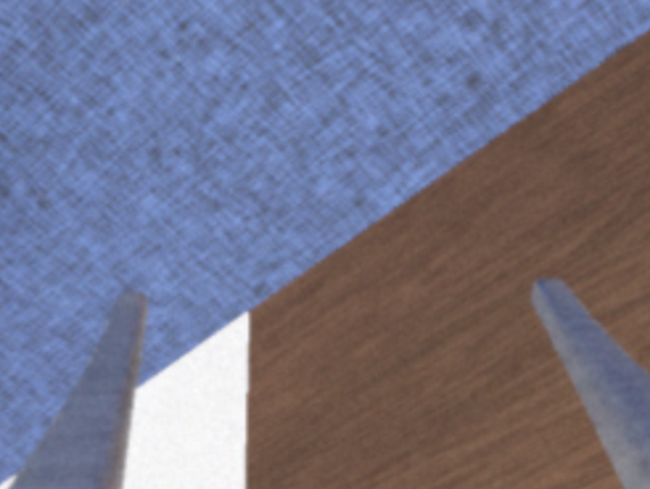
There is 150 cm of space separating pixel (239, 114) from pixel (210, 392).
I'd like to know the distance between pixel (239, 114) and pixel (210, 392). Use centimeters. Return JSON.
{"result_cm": 150}

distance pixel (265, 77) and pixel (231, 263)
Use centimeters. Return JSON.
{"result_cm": 16.1}

